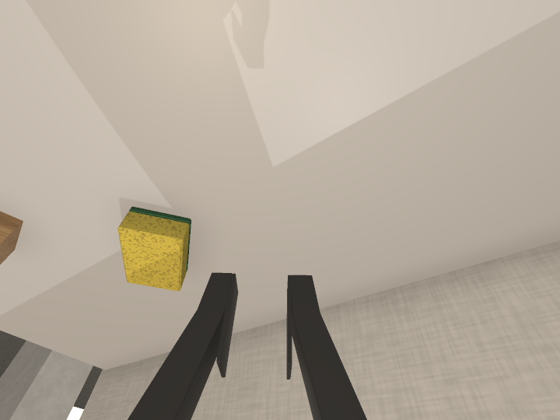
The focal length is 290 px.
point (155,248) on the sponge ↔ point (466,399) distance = 30 cm
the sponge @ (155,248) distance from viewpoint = 26 cm
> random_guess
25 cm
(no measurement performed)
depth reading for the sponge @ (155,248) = 26 cm
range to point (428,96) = 19 cm
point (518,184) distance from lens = 24 cm
